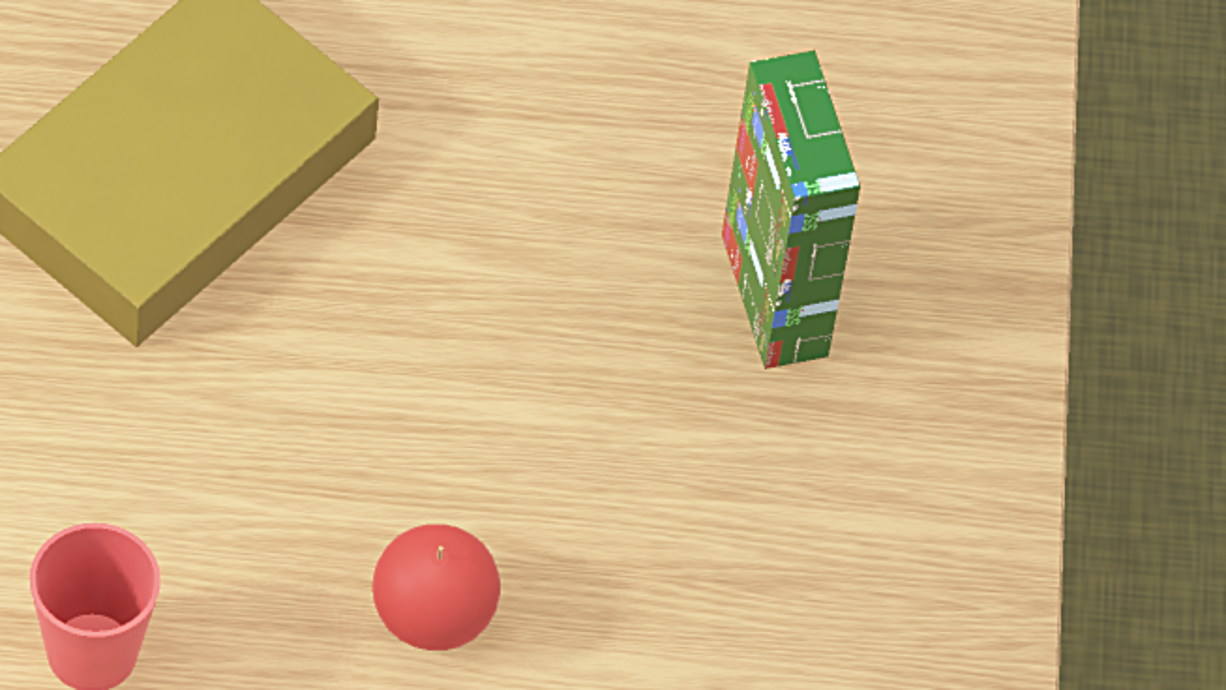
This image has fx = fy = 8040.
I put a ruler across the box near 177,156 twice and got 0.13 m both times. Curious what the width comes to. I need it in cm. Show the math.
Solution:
True size ~ 13.0 cm (given)
So the width is 13.0 cm.
